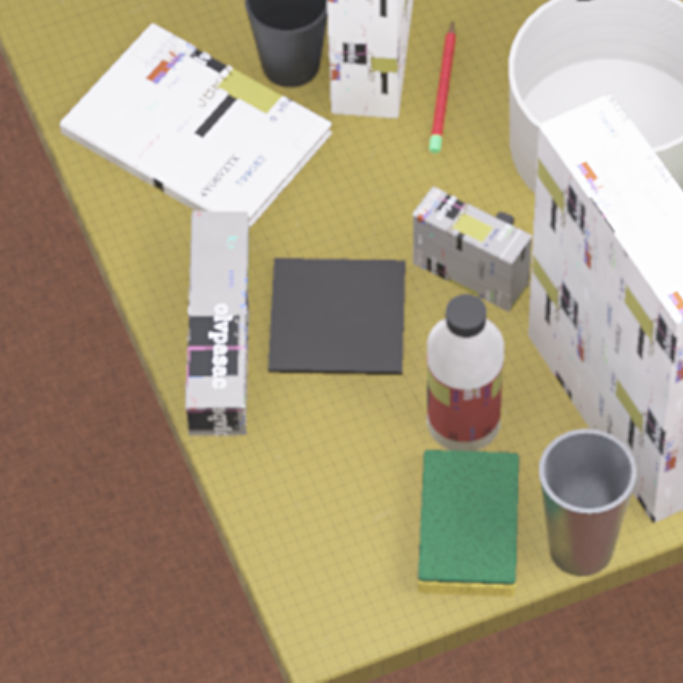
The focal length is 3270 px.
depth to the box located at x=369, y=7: 2.55m.
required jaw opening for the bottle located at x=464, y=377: 0.05m.
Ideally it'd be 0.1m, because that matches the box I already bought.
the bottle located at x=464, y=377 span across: 0.05m.
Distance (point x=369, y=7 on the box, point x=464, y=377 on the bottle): 0.33m.
